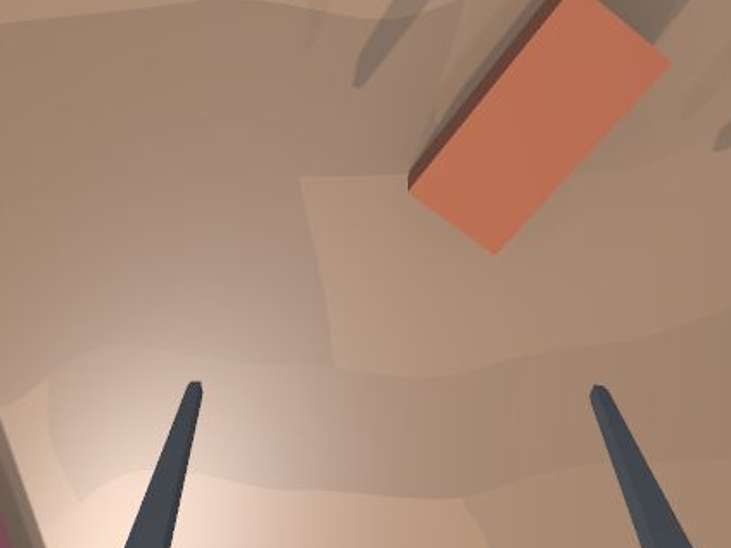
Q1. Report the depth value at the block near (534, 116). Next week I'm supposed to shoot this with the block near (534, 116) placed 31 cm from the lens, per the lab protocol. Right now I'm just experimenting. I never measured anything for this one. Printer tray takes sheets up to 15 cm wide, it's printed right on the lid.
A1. 15.2 cm

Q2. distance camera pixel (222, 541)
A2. 24.2 cm

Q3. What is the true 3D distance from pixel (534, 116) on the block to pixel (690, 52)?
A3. 4.3 cm

